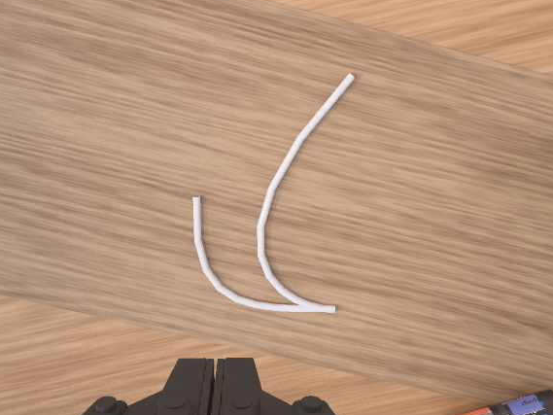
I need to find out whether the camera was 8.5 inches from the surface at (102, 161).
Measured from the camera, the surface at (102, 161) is 13.5 inches away.
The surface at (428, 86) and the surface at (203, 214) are 6 inches apart.
